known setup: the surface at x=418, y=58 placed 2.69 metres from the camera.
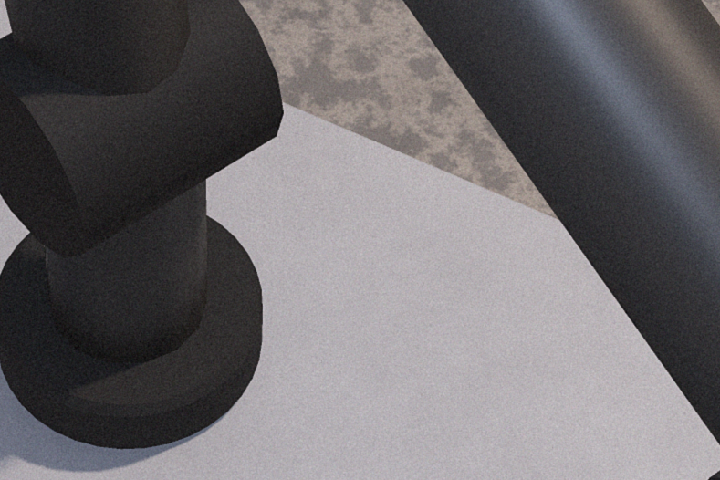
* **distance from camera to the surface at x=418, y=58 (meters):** 2.69
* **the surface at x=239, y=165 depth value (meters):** 1.54
